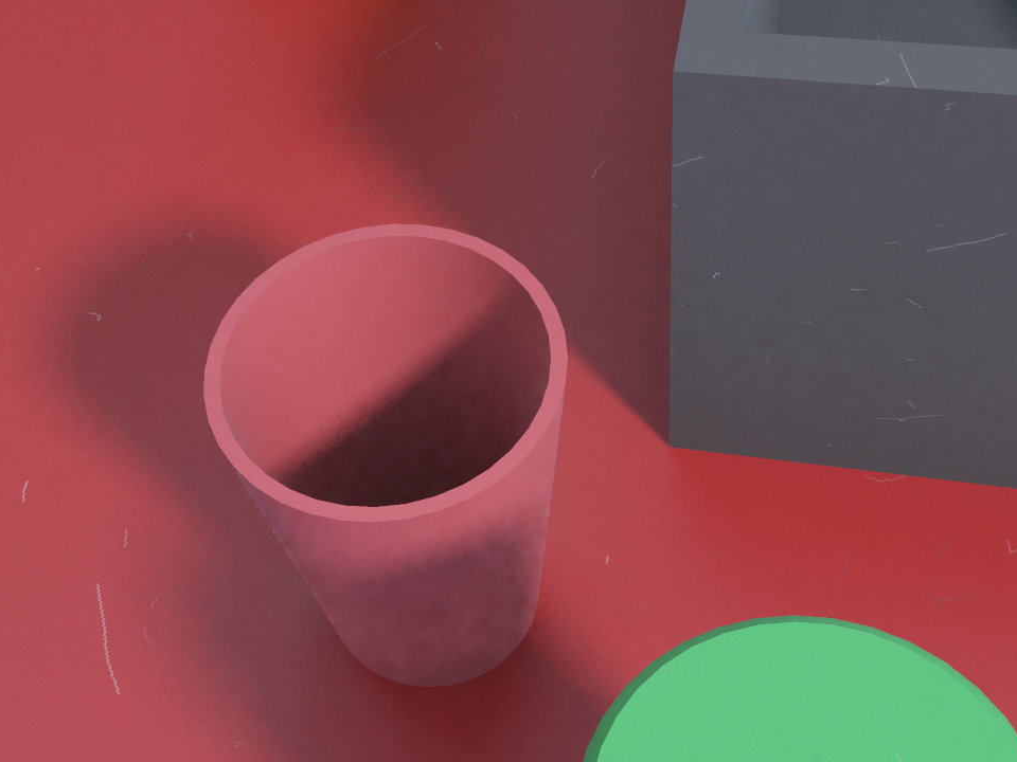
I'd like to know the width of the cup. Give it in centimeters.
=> About 6.2 centimeters
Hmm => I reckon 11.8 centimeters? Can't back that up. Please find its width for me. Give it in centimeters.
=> About 6.2 centimeters
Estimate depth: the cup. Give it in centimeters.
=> About 36.3 centimeters
